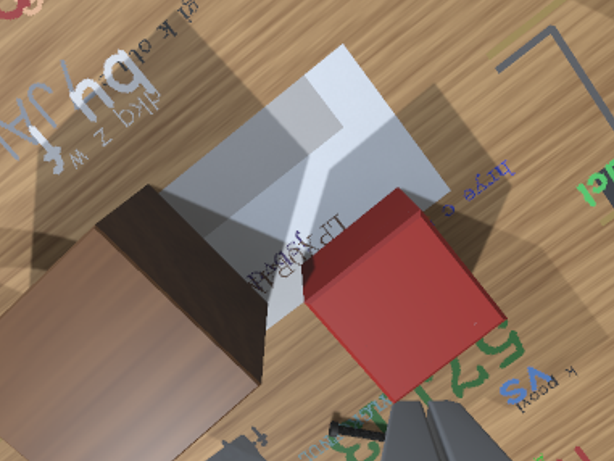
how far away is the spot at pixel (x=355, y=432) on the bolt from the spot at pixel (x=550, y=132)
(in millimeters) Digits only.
102
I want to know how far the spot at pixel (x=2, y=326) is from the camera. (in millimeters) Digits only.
135
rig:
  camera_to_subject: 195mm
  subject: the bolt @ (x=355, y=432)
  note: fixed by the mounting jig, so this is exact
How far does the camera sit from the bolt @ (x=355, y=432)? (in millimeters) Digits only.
195
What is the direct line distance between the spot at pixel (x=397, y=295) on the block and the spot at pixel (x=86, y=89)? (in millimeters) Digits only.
96
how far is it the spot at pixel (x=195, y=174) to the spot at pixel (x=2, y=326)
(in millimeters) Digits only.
66
